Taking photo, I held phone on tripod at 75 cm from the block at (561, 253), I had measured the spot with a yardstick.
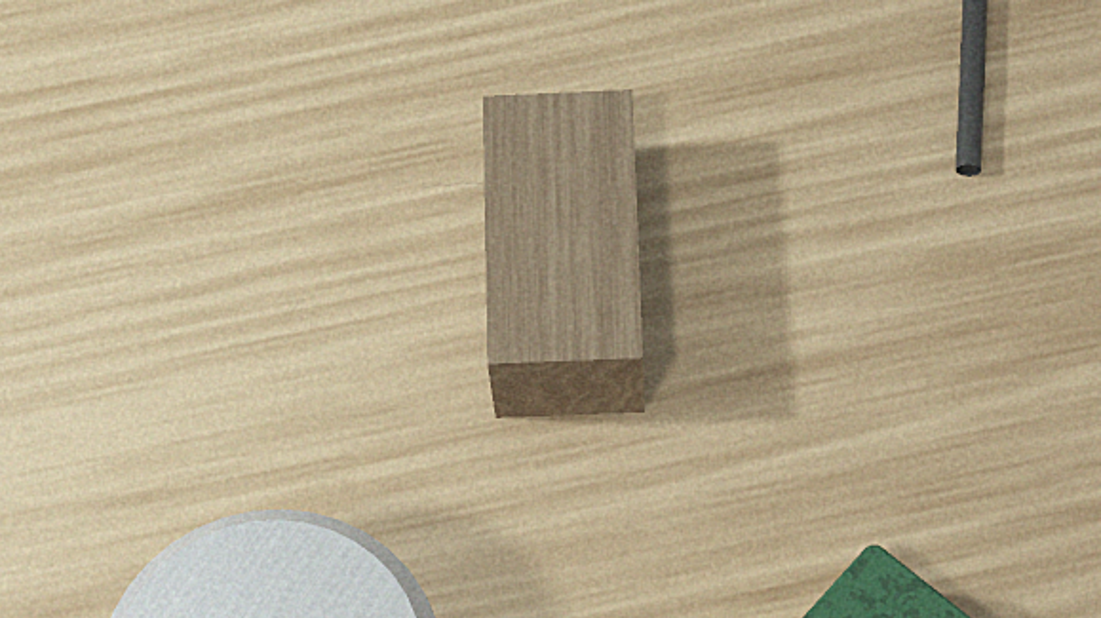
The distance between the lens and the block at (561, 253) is 75 cm.
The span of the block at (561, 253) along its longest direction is 8.2 cm.
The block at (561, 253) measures 3.8 cm across.
